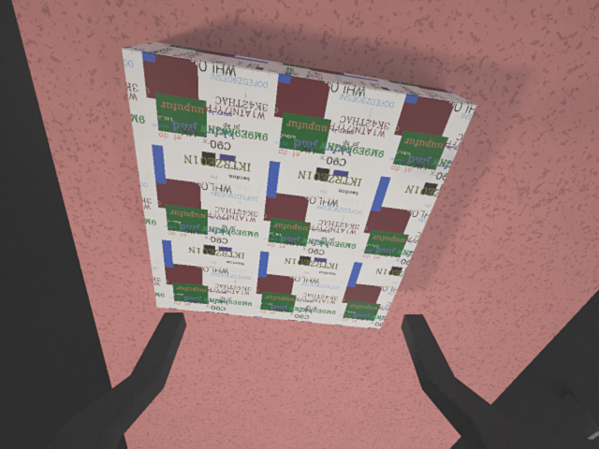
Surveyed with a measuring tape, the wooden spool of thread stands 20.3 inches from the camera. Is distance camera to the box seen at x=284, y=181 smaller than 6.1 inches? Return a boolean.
false
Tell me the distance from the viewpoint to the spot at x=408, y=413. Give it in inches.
20.2
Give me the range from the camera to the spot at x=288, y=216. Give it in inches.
9.8
